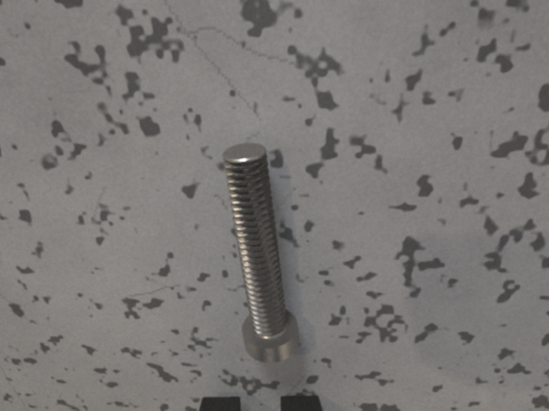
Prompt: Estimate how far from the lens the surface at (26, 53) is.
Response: 75mm

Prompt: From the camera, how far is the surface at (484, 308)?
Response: 96mm

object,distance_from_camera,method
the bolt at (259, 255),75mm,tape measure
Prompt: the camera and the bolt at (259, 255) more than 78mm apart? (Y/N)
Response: N

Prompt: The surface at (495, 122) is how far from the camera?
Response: 69mm

